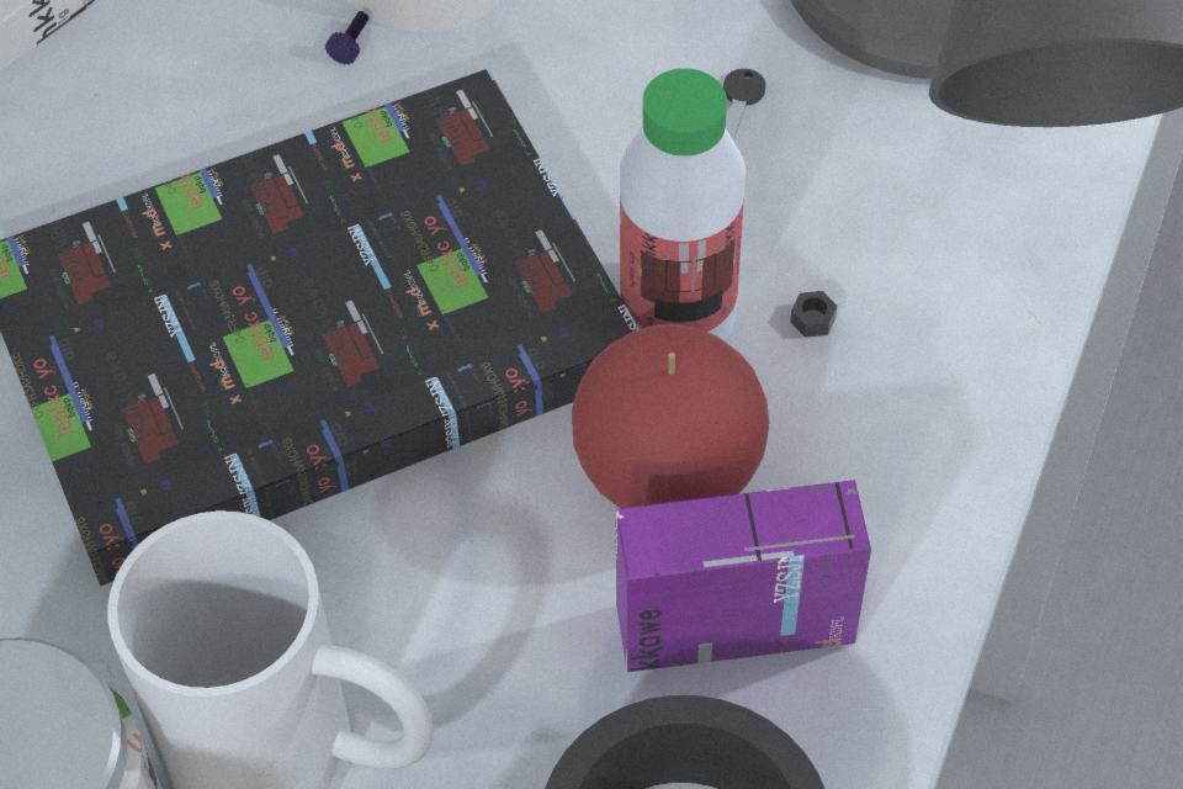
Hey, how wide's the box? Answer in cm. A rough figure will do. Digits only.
9
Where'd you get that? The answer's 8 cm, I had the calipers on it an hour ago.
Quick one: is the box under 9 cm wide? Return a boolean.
true
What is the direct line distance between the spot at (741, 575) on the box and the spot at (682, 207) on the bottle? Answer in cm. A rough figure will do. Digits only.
13
